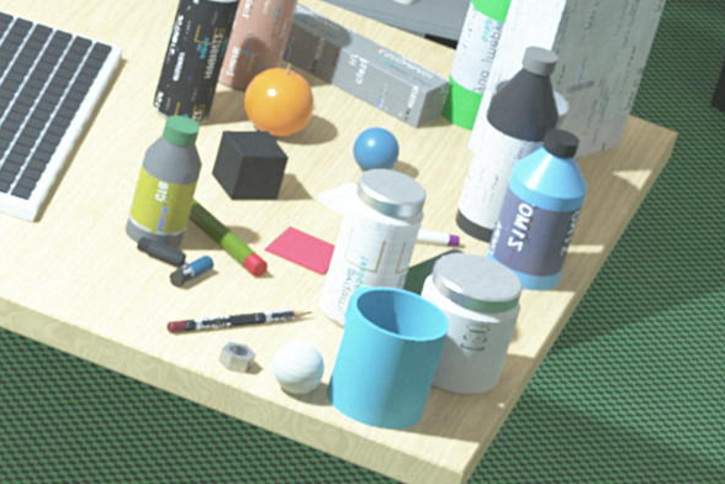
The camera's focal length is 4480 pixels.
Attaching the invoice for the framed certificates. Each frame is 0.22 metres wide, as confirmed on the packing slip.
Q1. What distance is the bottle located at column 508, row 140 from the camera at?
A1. 3.96 metres

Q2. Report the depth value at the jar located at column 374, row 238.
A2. 3.75 metres

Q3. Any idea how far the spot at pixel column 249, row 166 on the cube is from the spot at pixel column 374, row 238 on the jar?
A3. 0.23 metres

